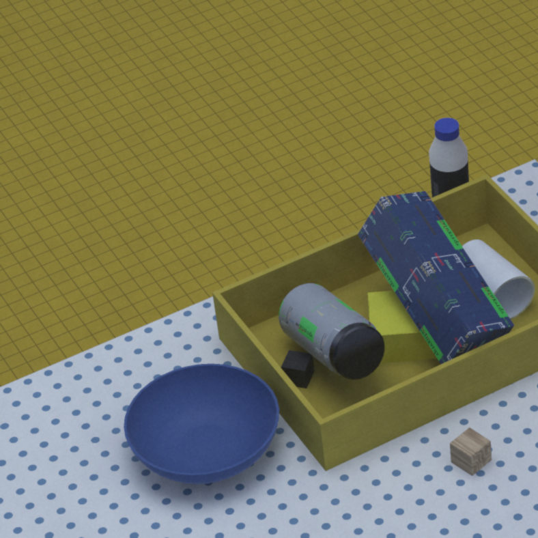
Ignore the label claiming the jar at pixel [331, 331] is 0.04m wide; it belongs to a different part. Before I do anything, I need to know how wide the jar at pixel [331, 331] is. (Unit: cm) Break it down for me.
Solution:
Depth ≈ 283.4 cm
Opposite edges: (313, 356), (349, 307)
Size in the image = √((349 − 313)² + (356 − 307)²) = 61 px
Focal length ≈ 2480 px
Physical size = depth × size in the image ÷ focal length = 283.4 × 61 ÷ 2480 = 7.0 cm
